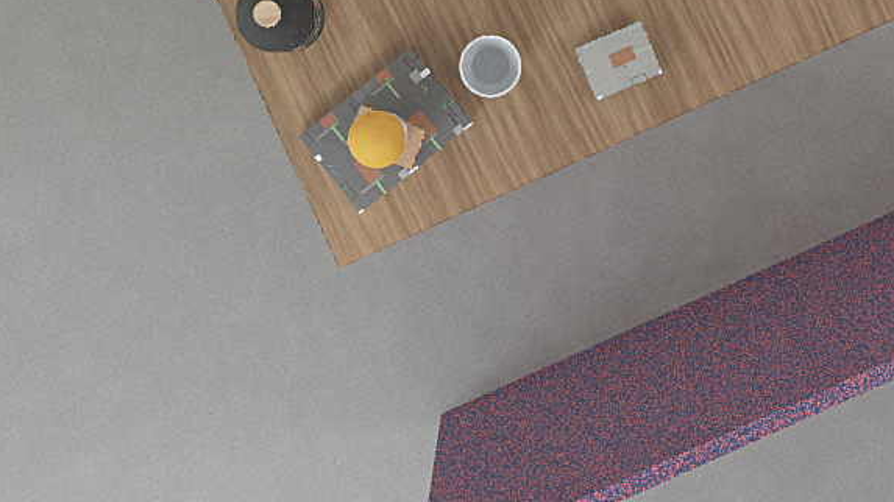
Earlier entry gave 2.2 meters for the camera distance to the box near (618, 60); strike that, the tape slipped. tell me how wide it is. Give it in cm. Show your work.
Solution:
Distance from the camera ≈ 304.6 cm
Endpoints: (585, 74), (651, 46)
Apparent size = sqrt((651 - 585)^2 + (74 - 46)^2) = 72 px
Focal length ≈ 2440 px
Real size = distance from the camera * apparent size / focal length = 304.6 * 72 / 2440 = 9.0 cm
